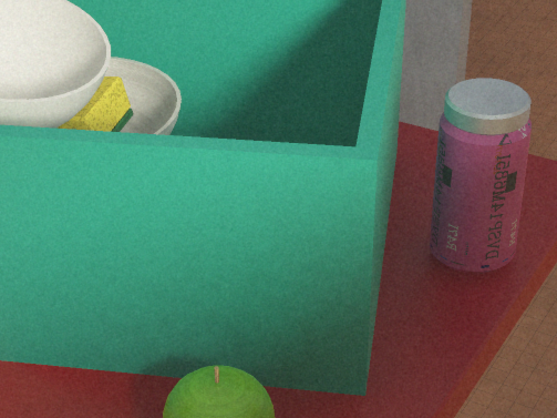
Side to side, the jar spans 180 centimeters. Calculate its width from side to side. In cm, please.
That 180 centimeters doesn't fit this picture. I'd estimate 5.9 centimeters.

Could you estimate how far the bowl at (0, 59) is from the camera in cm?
Around 89.3 centimeters

